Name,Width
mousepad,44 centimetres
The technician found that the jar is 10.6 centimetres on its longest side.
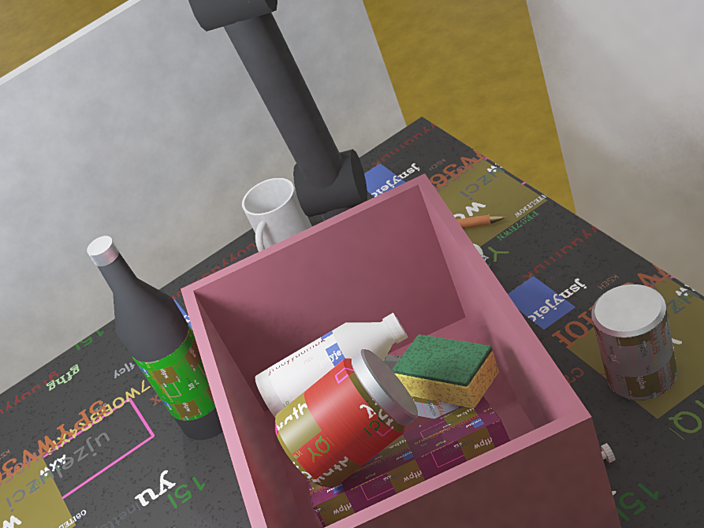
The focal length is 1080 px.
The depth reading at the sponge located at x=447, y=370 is 89.3 centimetres.
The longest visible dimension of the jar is 10.6 centimetres.
